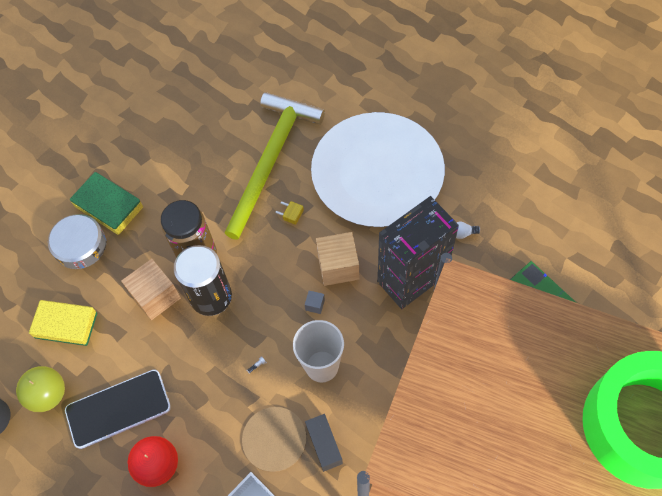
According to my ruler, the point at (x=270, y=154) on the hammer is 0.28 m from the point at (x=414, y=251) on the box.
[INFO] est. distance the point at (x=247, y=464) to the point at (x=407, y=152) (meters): 0.434
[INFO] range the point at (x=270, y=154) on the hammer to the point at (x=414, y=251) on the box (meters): 0.28
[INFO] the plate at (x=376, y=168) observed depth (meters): 1
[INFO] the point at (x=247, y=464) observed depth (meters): 0.848
